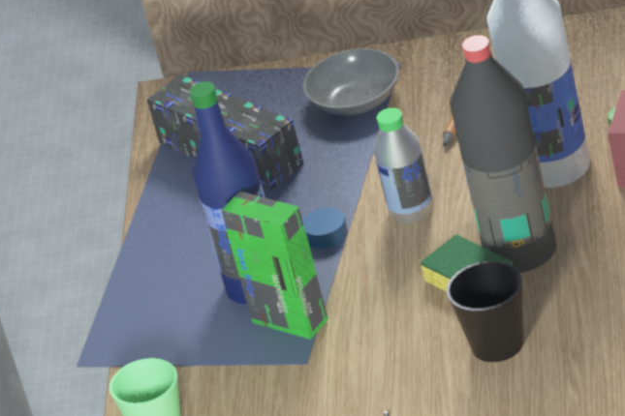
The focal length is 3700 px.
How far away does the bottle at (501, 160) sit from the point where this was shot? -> about 432 cm
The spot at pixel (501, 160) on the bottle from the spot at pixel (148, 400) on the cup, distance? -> about 50 cm
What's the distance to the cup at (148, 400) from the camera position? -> about 437 cm
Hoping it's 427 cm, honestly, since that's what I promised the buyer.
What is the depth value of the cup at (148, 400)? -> about 437 cm
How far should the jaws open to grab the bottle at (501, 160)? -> about 9 cm
